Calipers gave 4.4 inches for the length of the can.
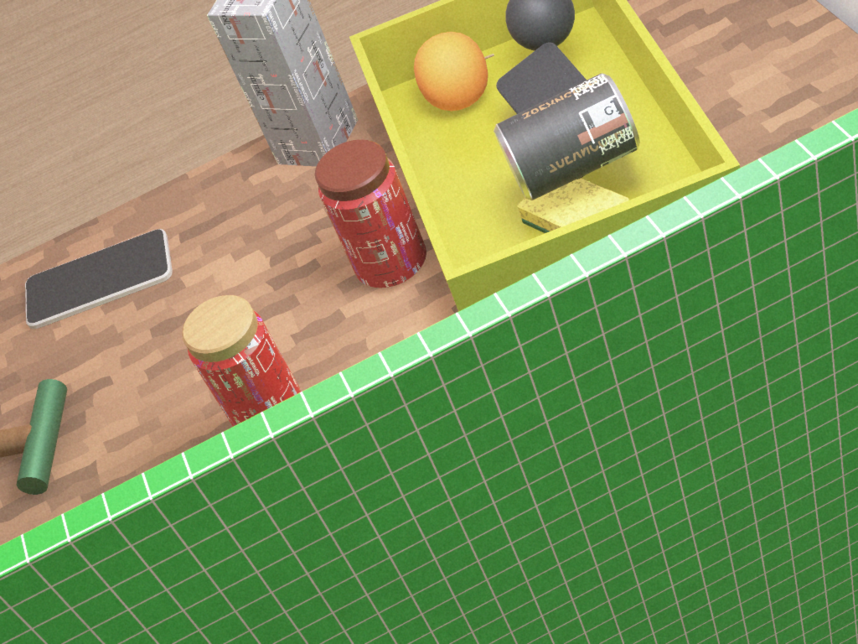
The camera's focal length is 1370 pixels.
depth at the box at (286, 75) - 51.7 inches
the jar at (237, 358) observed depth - 42.7 inches
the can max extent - 4.4 inches
